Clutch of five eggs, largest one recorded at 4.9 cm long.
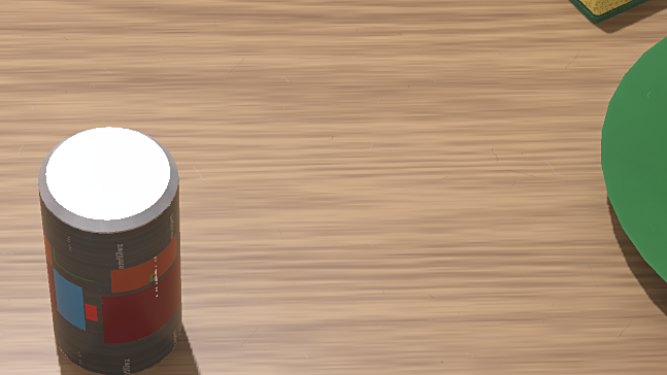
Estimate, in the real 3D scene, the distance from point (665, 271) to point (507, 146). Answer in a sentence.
It's about 13 cm.

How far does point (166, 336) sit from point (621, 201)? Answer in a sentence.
My estimate is 25.8 cm.

